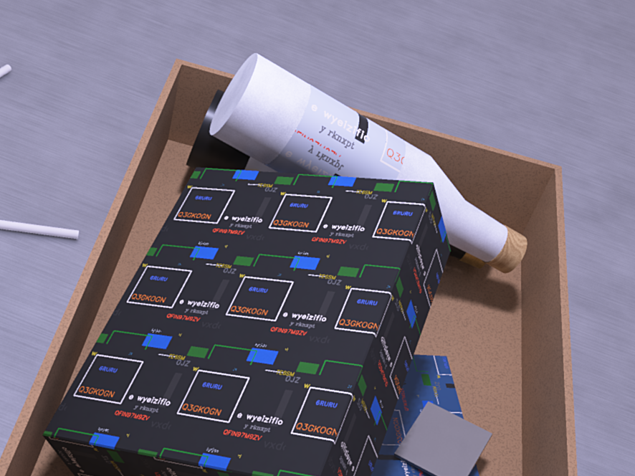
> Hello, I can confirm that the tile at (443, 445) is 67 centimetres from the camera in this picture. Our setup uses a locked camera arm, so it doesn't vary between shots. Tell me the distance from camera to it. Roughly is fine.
The answer is 67 centimetres.
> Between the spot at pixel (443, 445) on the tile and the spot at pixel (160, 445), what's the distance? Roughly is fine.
It comes to 20 centimetres.
